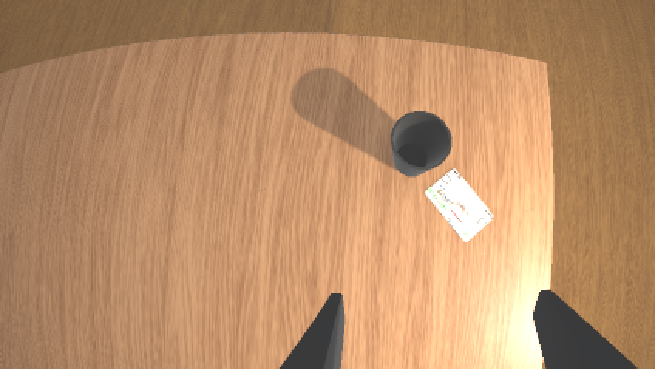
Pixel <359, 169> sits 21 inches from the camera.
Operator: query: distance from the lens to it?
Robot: 21 inches.
